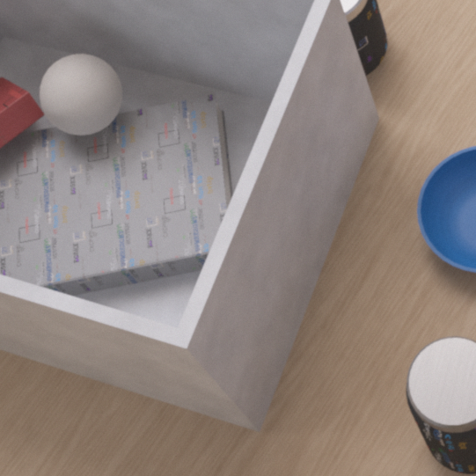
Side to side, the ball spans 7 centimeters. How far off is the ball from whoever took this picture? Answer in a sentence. The depth of the ball is 120.3 centimeters.
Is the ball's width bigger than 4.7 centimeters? yes
